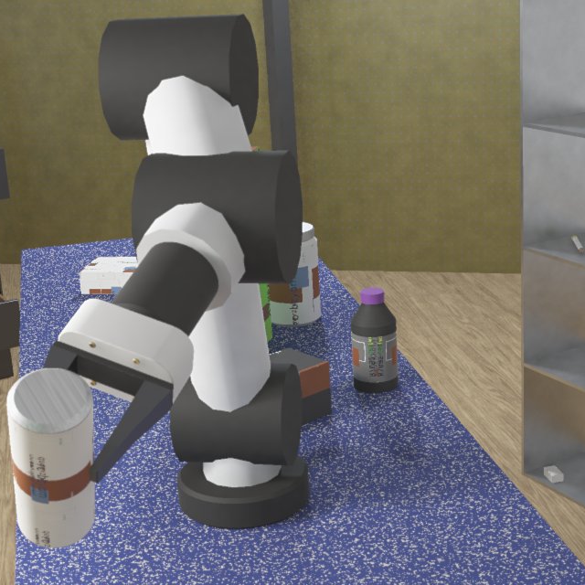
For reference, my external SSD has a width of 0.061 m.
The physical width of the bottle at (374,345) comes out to 0.056 m.
